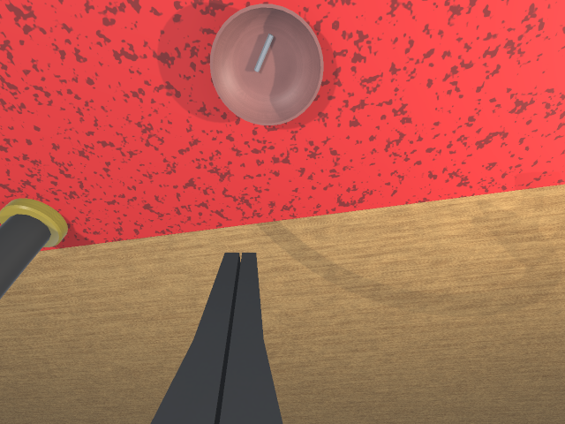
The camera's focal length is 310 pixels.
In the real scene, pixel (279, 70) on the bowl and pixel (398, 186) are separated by 9 in, point to point.
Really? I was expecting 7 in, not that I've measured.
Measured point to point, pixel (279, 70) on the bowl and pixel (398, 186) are 9 in apart.
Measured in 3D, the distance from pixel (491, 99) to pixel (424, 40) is 5 in.
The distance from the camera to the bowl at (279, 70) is 13 in.
